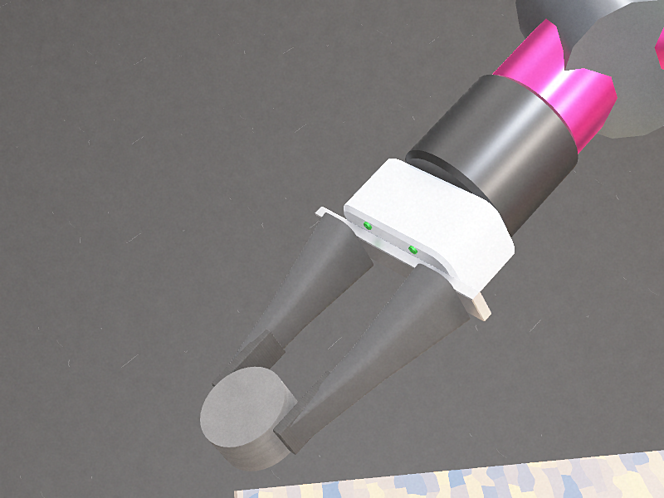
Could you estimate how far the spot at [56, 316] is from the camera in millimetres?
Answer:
2291 millimetres
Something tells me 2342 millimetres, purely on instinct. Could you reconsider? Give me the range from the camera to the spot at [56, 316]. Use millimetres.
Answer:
2291 millimetres
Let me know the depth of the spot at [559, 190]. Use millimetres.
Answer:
2571 millimetres
